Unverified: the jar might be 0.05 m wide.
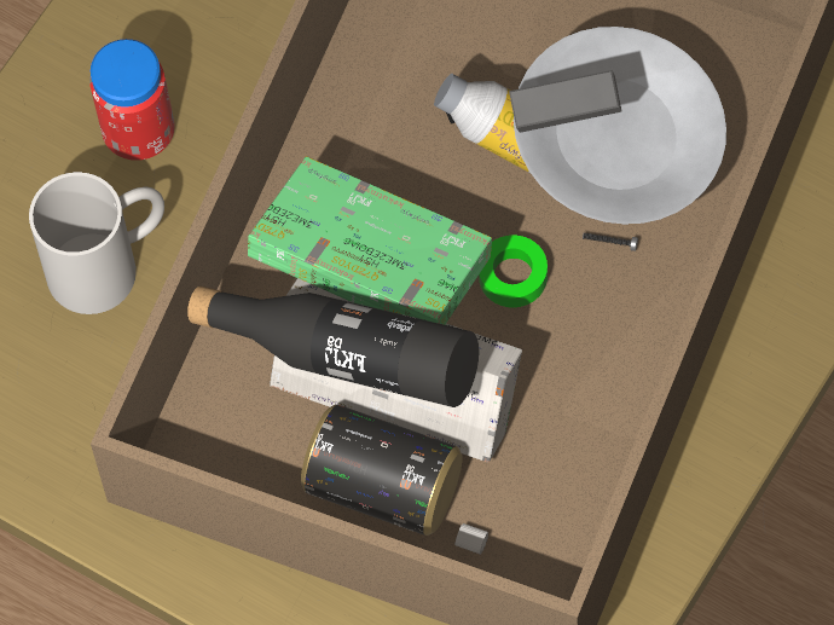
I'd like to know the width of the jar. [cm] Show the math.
Depth ≈ 343.2 cm
Edge pixels: (96, 107), (167, 91)
Size in pixels = √((167 - 96)² + (107 - 91)²) = 73 px
Focal length ≈ 4280 px
True size = depth · size in pixels / focal length = 343.2 · 73 / 4280 = 5.9 cm
